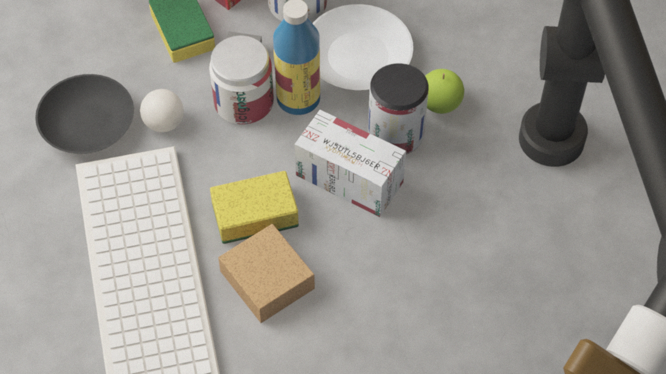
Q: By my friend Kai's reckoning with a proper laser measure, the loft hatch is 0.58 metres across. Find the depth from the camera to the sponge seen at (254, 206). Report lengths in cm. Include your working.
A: Actual span ≈ 10.1 cm
Edges: (215, 216), (294, 197)
Span in the image = √((294 − 215)² + (216 − 197)²) = 81 px
Focal length ≈ 1300 px
Distance = focal length × actual span ÷ span in the image = 1300 × 10.1 ÷ 81 = 162.1 cm
